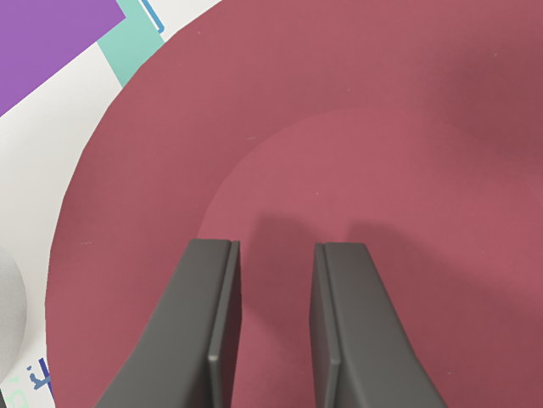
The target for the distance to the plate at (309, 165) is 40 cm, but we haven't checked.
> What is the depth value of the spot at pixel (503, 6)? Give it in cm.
The spot at pixel (503, 6) sits about 8.9 cm away.
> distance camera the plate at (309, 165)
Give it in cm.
Roughly 10.6 cm from the viewpoint.
